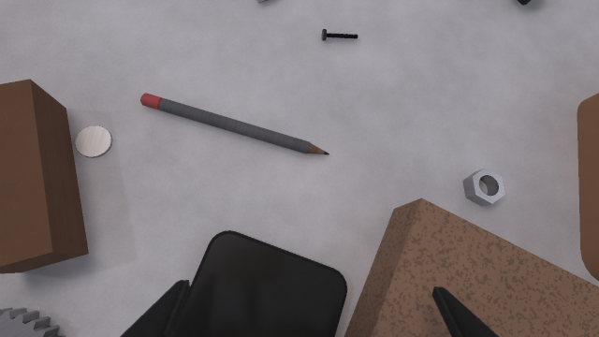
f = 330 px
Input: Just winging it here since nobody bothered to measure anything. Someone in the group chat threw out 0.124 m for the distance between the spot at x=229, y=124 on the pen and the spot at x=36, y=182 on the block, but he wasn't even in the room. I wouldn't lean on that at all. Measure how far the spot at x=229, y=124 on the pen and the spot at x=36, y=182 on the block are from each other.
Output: 0.093 m.
